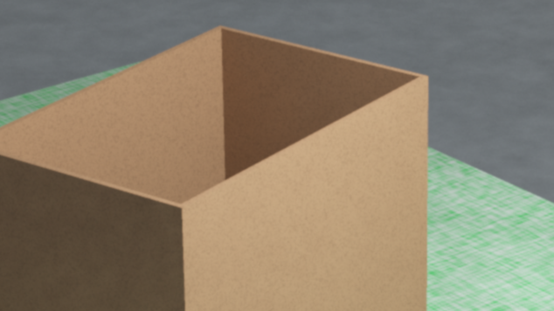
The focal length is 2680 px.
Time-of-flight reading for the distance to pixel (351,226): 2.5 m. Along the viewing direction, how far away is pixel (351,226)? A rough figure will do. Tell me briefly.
Depth: 2.5 m.

